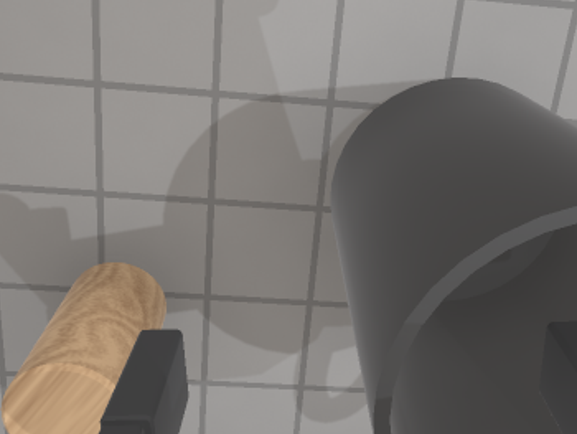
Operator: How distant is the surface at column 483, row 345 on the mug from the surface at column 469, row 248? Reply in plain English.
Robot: Around 0.103 metres.
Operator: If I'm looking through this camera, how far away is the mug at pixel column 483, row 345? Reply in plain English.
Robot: The mug at pixel column 483, row 345 sits about 0.195 metres away.
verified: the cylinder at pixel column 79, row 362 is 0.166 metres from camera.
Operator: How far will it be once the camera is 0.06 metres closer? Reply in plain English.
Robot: That comes to 0.106 metres.
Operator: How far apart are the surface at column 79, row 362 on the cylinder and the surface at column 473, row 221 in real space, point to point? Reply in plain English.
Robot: It comes to 0.11 metres.
